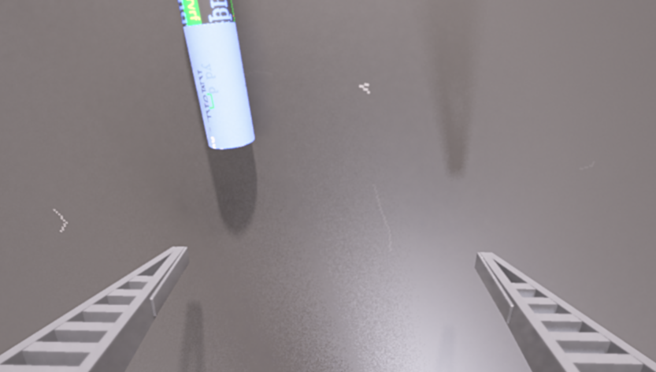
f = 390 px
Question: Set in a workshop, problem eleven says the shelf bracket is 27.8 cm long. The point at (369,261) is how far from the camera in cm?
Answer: Roughly 15.2 cm.

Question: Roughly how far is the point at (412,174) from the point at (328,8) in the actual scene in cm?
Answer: Roughly 6.1 cm.

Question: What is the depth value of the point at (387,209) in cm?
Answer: Roughly 14.4 cm.

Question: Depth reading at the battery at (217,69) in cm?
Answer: Roughly 11 cm.

